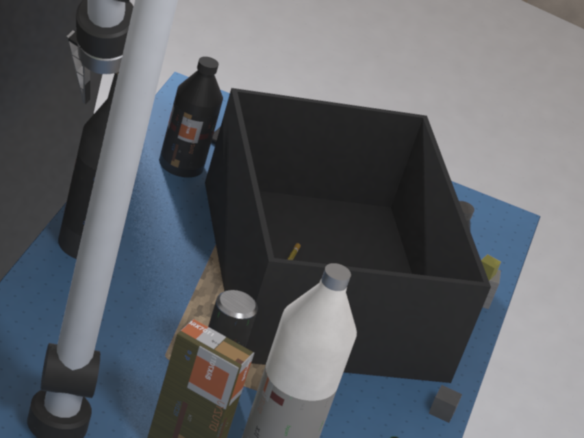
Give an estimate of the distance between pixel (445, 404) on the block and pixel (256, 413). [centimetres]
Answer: The 3D distance between pixel (445, 404) on the block and pixel (256, 413) comes to 33 centimetres.
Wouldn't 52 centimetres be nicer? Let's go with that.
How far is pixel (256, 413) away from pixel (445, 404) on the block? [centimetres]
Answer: The straight-line distance between pixel (445, 404) on the block and pixel (256, 413) is 33 centimetres.
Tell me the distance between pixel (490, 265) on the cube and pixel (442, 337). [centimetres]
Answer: The Euclidean distance from pixel (490, 265) on the cube to pixel (442, 337) measures 21 centimetres.
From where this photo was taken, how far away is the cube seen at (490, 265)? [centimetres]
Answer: Measured from the camera, the cube seen at (490, 265) is 243 centimetres away.
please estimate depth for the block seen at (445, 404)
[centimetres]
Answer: The z-distance from the camera to the block seen at (445, 404) is 223 centimetres.
